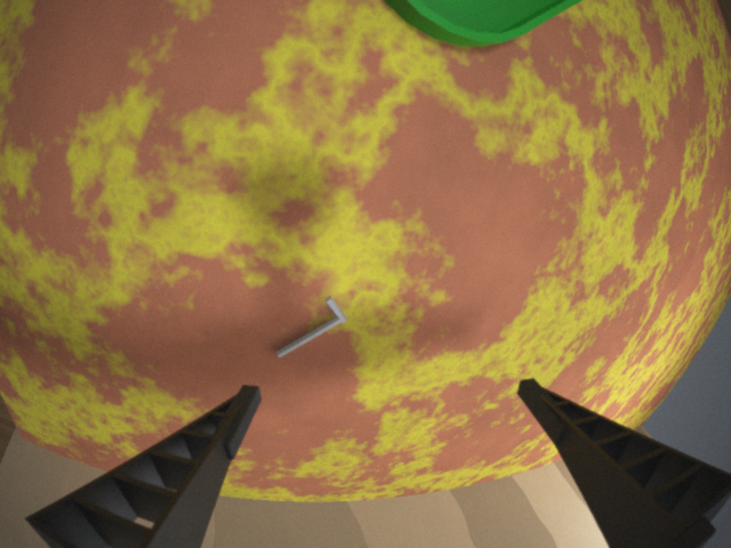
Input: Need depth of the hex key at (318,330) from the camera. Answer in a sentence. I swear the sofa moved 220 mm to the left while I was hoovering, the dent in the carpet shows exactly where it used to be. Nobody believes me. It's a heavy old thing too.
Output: The z-distance from the camera to the hex key at (318,330) is 163 mm.
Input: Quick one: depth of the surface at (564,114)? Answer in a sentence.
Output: Relative to the camera, the surface at (564,114) sits at a depth of 143 mm.
